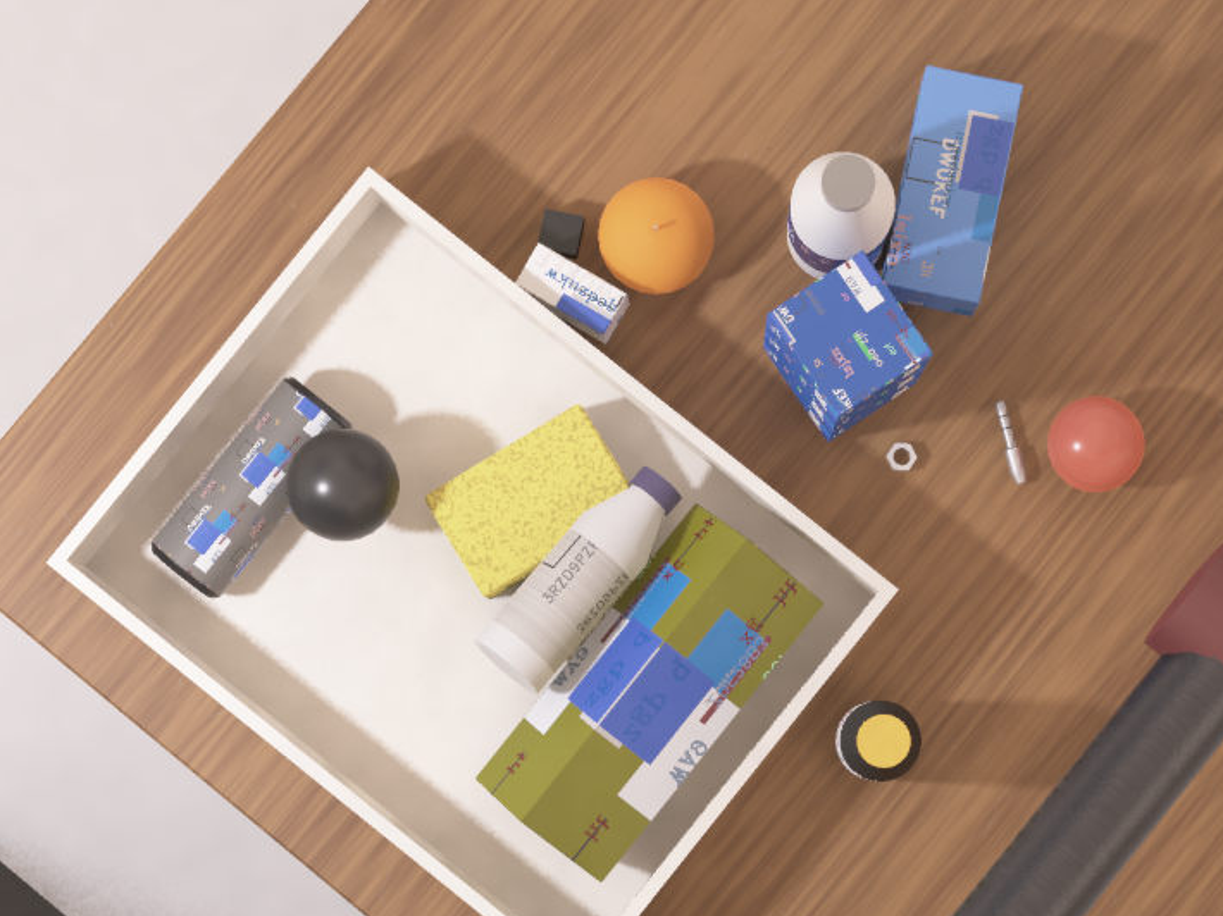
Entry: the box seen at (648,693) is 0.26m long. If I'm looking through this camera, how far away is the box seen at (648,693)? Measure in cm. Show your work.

Real span ≈ 26.0 cm (from the question)
Edges: (536, 832), (761, 551)
Apparent span = √((761 − 536)² + (832 − 551)²) = 360 px
Focal length ≈ 4040 px
Distance from the camera = focal length × real span / apparent span = 4040 × 26.0 / 360 = 291.8 cm
